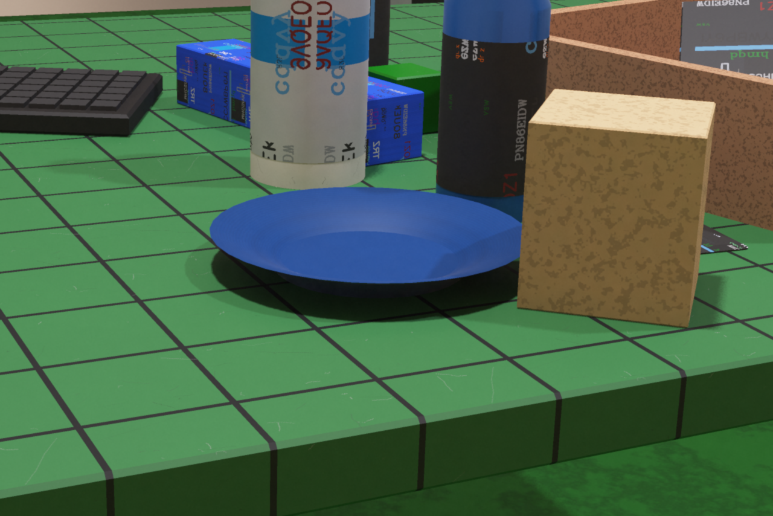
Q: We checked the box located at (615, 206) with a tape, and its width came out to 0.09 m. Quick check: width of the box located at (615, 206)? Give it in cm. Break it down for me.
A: Real span = 9.0 cm (as stated)
So the width is 9.0 cm.
